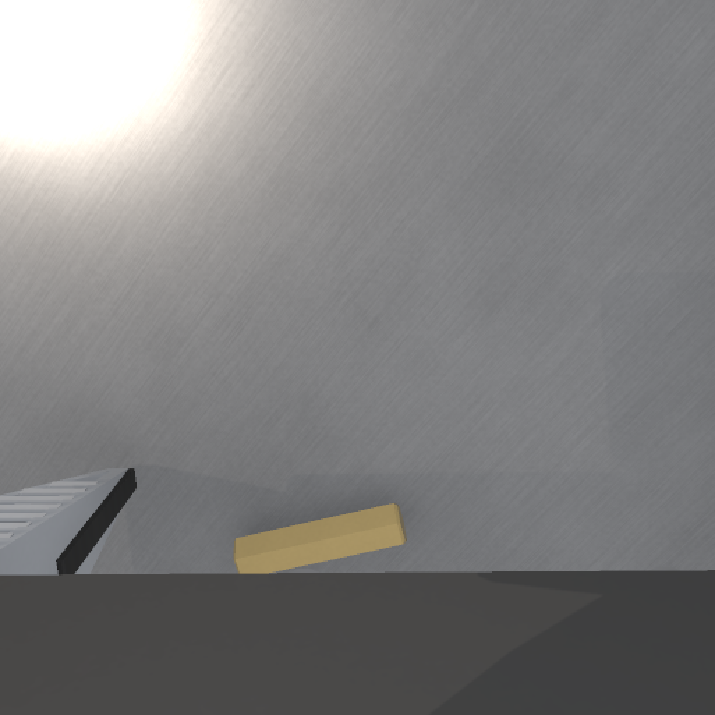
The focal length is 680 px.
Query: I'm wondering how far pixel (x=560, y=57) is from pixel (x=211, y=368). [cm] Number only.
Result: 7.9
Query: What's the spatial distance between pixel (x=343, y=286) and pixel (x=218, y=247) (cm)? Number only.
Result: 2.3
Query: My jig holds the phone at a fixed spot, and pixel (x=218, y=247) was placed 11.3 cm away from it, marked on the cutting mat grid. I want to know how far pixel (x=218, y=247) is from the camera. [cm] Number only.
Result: 11.3
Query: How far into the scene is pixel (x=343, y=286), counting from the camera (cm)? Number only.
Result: 11.4
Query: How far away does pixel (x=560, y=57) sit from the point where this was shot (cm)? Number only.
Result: 10.3
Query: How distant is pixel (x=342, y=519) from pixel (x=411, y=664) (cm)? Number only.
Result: 7.6
